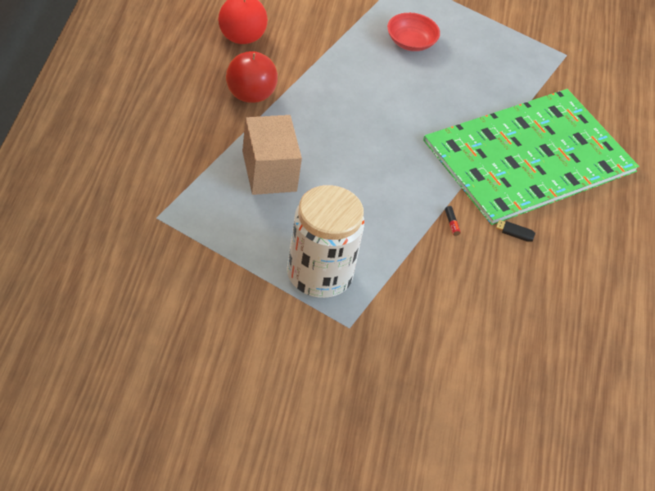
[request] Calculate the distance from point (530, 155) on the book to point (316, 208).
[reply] Around 0.4 metres.
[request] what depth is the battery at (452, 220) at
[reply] I'd estimate 1.62 metres.
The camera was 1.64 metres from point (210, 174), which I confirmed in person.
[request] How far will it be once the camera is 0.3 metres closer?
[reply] That would be 1.34 metres.
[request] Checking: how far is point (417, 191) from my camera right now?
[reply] The depth is 1.66 metres.
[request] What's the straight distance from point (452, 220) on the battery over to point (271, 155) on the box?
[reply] 0.25 metres
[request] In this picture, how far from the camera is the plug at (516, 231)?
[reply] It's 1.63 metres away.
